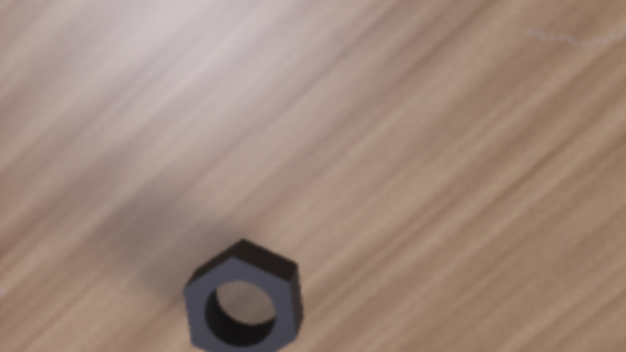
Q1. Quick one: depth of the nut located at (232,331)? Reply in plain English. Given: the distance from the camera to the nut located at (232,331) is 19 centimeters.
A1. The depth is 19 centimeters.

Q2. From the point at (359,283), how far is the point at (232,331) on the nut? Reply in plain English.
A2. Straight line: 2.3 centimeters.

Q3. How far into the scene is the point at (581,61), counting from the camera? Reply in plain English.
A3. The depth is 17.3 centimeters.

